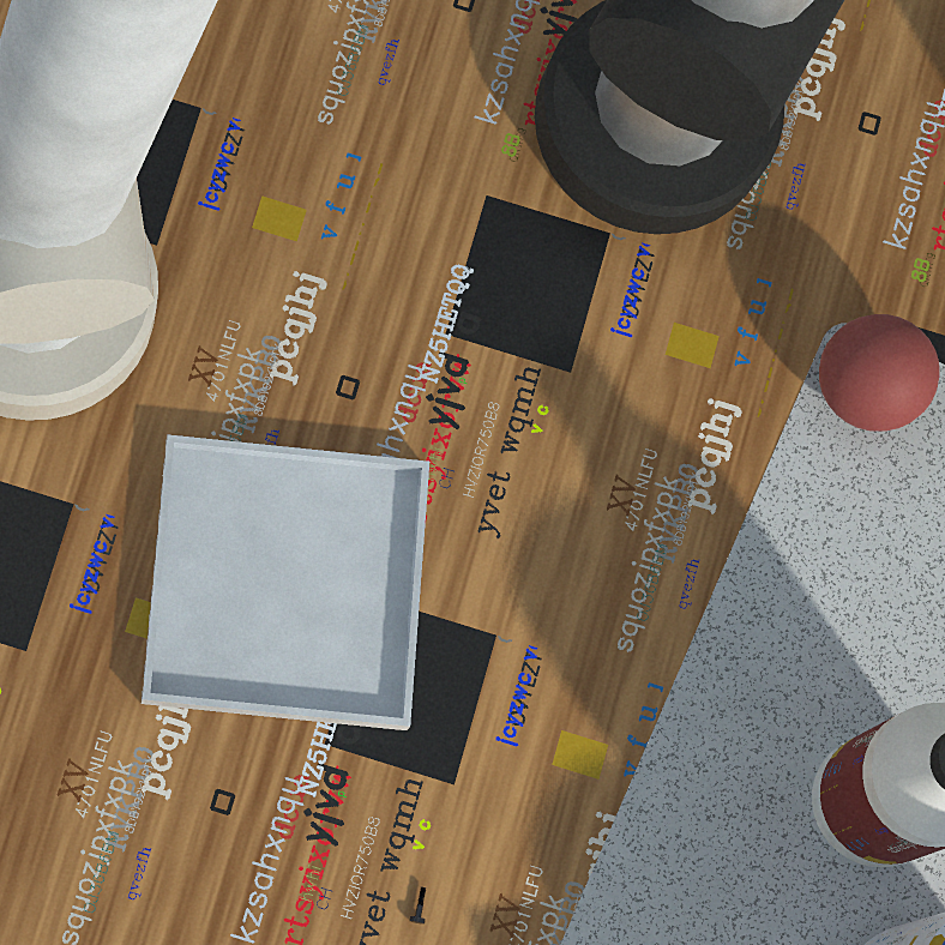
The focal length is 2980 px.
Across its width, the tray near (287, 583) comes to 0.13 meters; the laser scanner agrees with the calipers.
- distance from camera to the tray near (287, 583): 1.45 meters.
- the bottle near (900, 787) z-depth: 1.33 meters.
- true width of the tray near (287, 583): 0.13 meters.
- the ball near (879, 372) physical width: 0.06 meters.
